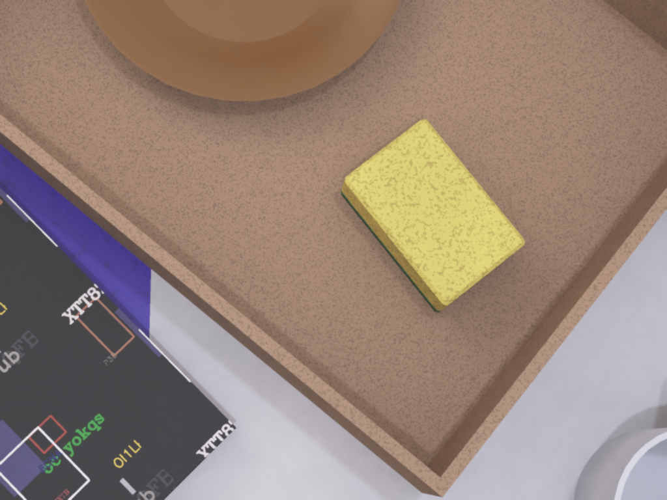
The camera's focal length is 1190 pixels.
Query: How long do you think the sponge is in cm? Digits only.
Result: 8.8
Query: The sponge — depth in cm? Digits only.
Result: 64.3
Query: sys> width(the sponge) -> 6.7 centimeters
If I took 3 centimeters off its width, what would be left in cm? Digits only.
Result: 3.7
